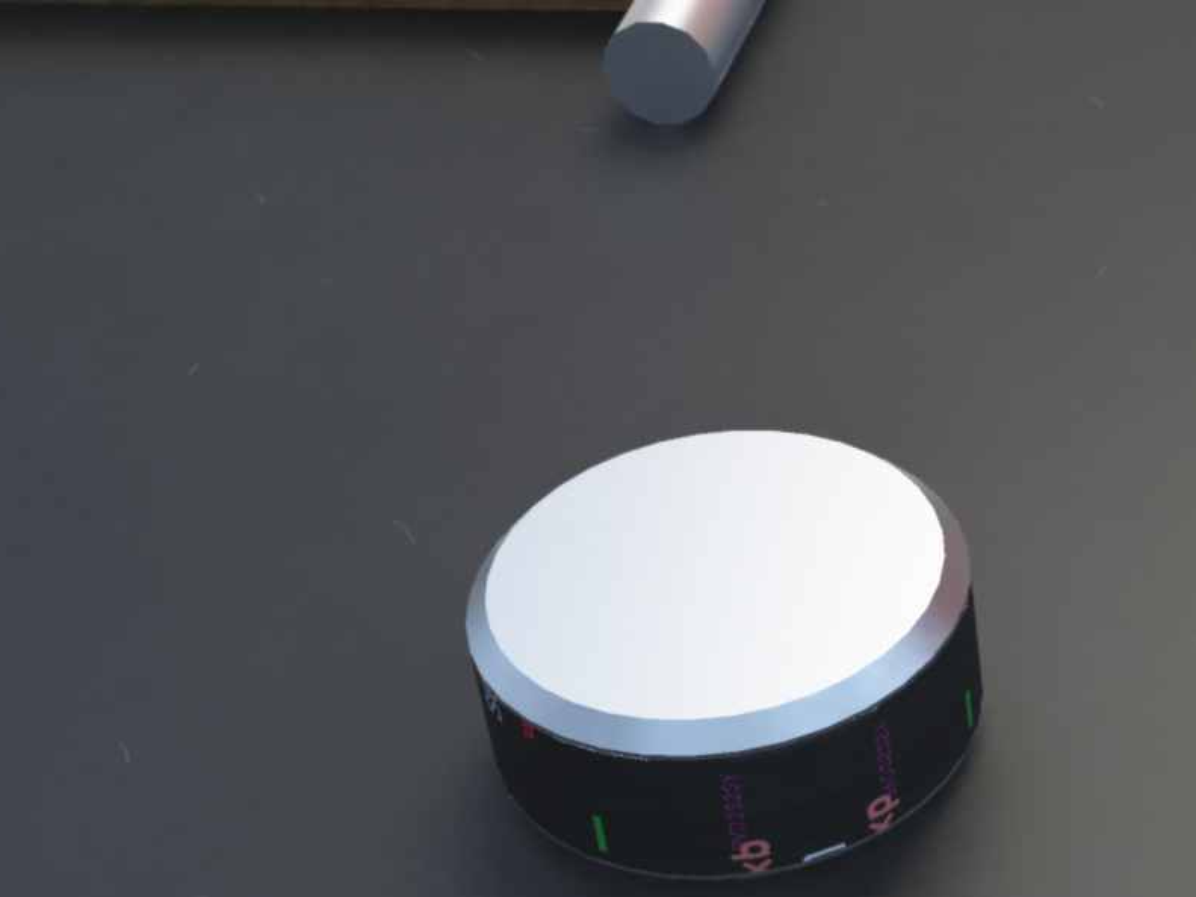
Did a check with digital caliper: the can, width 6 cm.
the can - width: 6 cm
